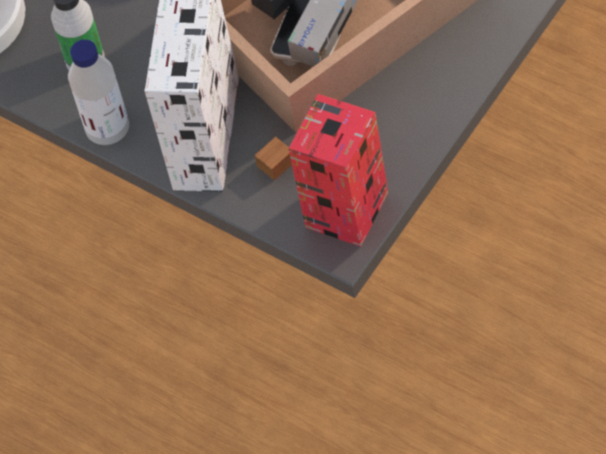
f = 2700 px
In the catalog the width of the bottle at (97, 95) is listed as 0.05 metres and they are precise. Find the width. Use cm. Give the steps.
Actual span = 5.0 cm (as stated)
There's nothing to calculate: the width is 5.0 cm.
